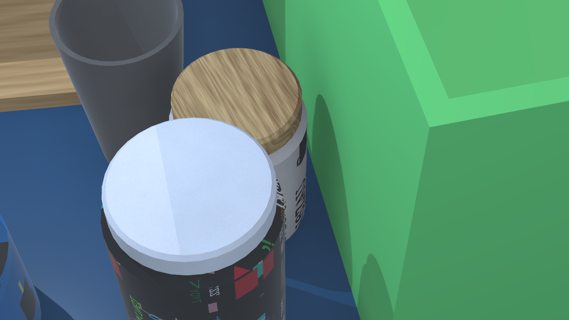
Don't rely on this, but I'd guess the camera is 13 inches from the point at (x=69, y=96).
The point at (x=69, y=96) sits 23.9 inches from the camera.
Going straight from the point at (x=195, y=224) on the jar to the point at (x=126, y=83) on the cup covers 5.2 inches.
